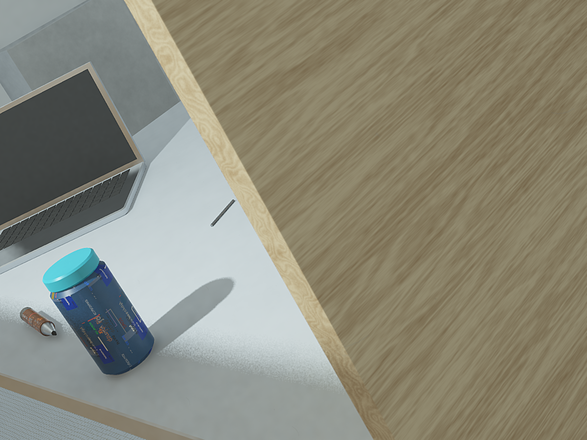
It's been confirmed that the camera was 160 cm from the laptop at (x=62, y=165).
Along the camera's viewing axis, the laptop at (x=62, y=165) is 160 cm out.
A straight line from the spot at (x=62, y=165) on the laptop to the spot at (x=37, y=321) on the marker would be 53 cm long.
